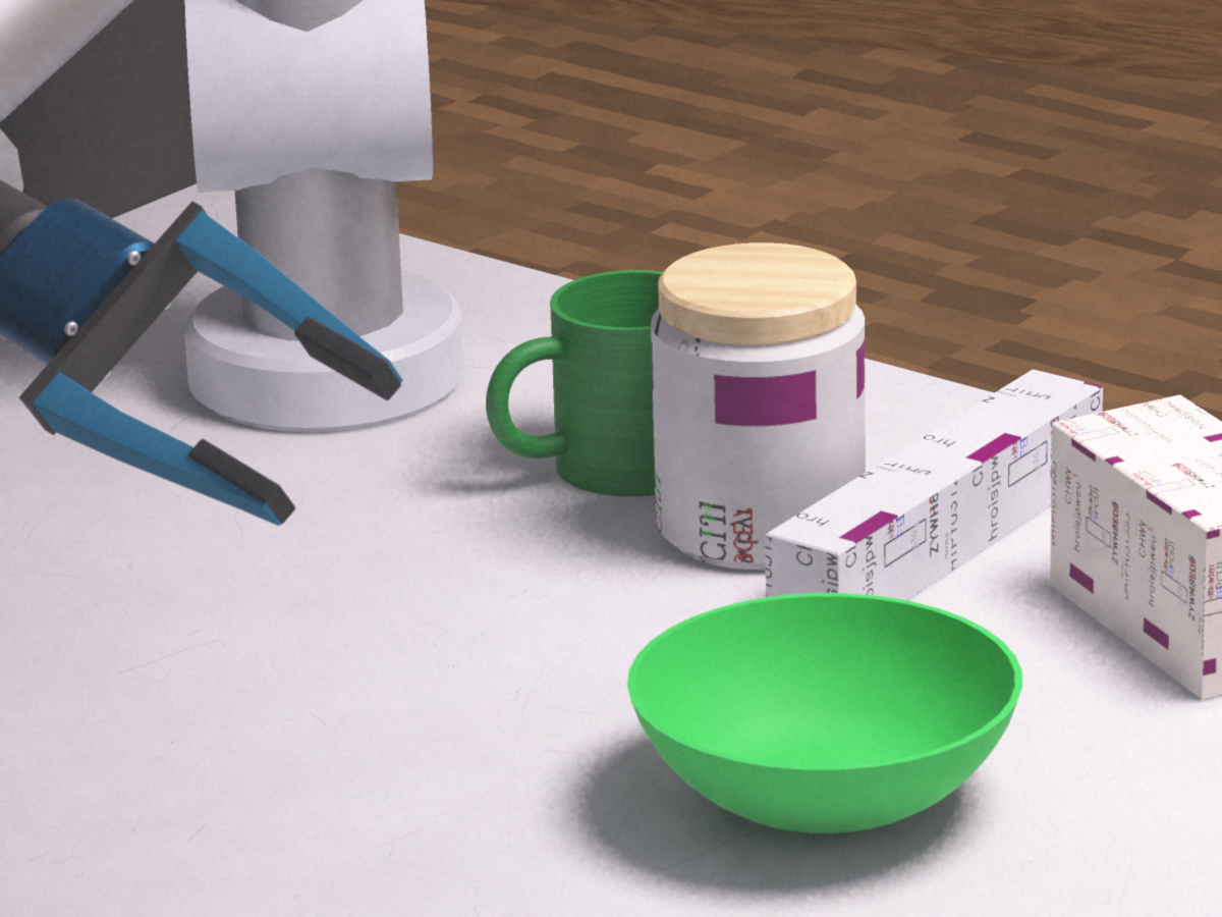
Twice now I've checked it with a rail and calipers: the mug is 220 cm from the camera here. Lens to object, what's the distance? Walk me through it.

Distance = 220.0 cm (from the question)
Answer: 220.0 cm
